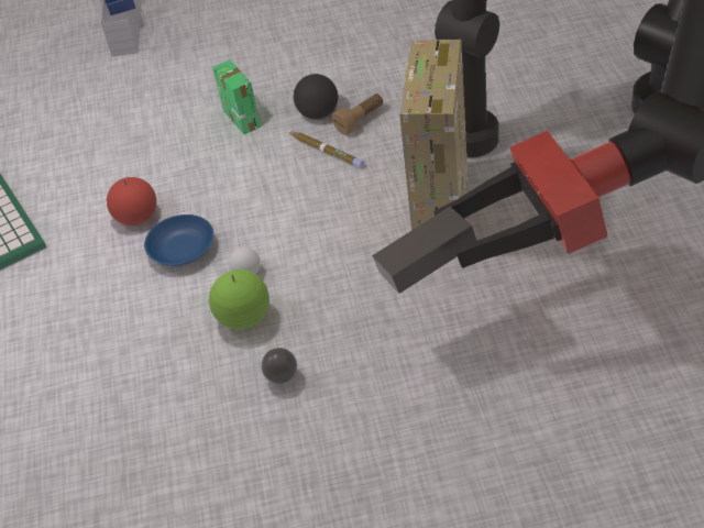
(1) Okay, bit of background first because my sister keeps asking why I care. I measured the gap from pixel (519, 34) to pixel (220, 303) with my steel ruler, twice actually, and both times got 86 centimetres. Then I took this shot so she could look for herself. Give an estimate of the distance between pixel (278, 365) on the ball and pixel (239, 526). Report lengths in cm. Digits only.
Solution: 23.4
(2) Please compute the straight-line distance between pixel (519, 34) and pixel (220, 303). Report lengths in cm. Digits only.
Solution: 86
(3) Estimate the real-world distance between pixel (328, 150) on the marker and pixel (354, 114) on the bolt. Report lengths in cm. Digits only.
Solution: 8.4
